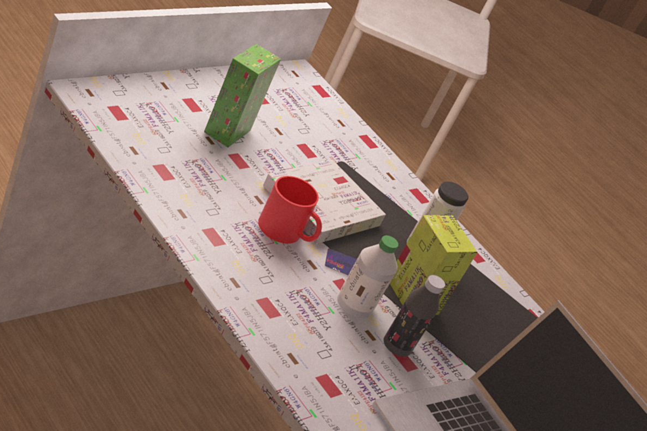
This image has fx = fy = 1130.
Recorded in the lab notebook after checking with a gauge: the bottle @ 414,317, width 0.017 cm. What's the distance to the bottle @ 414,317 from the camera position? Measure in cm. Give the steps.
0.017 cm can't be right, so I'll go by the picture.
Physical size ≈ 5.3 cm
Endpoints: (402, 306), (430, 323)
Size in pixels = √((430 - 402)² + (323 - 306)²) = 33 px
Distance from the camera = focal length · physical size / size in pixels = 1130 · 5.3 / 33 = 181.5 cm
